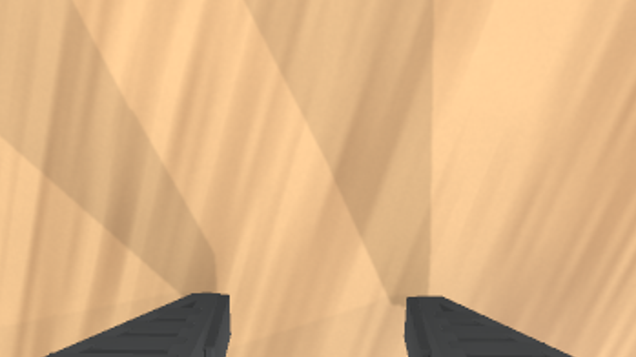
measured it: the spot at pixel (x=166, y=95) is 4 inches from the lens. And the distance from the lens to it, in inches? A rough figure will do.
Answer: 4
